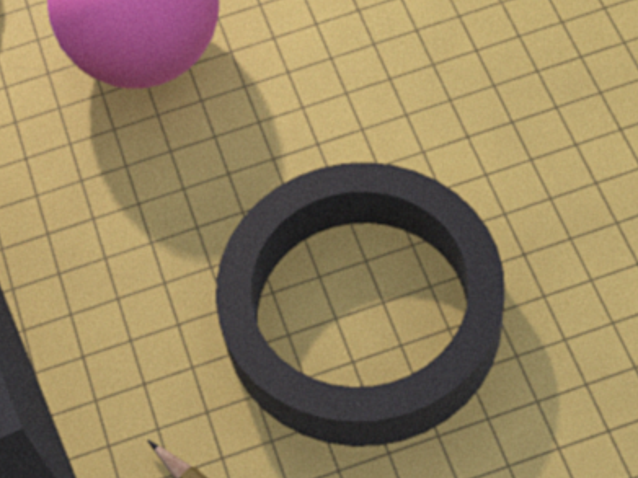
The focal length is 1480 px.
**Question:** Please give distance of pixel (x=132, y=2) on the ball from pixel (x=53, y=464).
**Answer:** about 0.182 m

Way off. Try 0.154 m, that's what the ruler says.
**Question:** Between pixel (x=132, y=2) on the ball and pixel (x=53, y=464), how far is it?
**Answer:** 0.154 m

